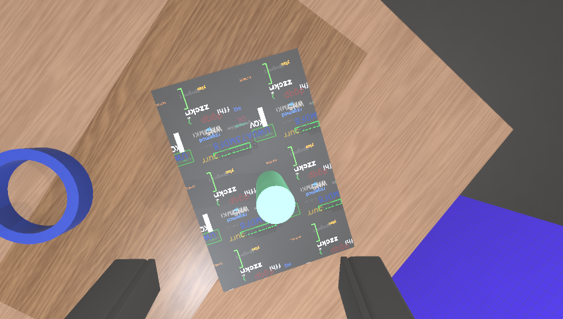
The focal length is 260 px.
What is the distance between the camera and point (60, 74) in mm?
280 mm
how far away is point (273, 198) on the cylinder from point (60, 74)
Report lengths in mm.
269 mm
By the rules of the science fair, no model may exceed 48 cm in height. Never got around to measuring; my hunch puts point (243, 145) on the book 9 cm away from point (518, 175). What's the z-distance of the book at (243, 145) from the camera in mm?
282 mm
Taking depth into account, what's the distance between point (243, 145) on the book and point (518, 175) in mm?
1339 mm
